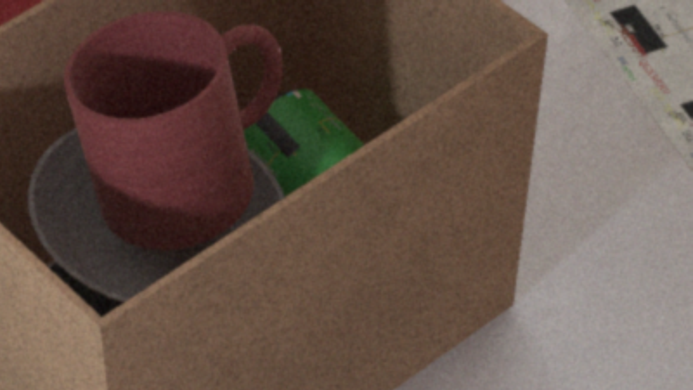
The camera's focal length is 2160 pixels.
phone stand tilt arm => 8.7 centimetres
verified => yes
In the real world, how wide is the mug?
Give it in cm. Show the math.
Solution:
Distance ≈ 112.2 cm
Endpoints: (73, 114), (245, 144)
Span in pixels = √((245 − 73)² + (144 − 114)²) = 175 px
Real span = distance × span in pixels ÷ focal length = 112.2 × 175 ÷ 2160 = 9.1 cm
